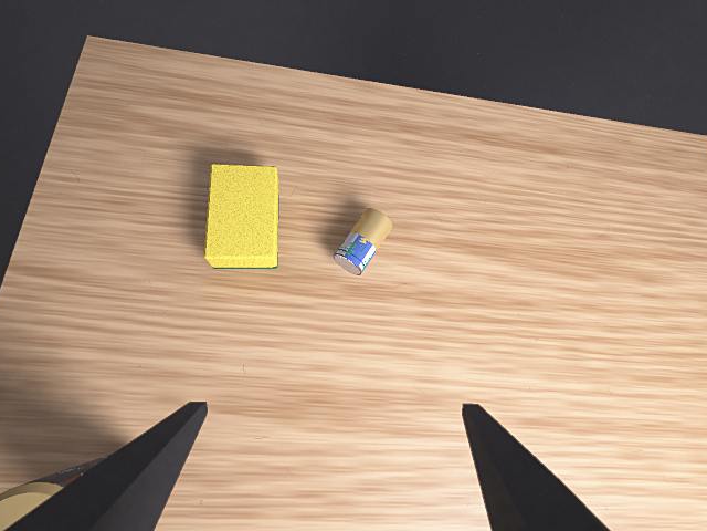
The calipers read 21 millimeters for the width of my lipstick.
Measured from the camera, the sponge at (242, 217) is 370 millimeters away.
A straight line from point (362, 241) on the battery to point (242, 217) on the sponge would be 114 millimeters long.
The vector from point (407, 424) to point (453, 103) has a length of 374 millimeters.
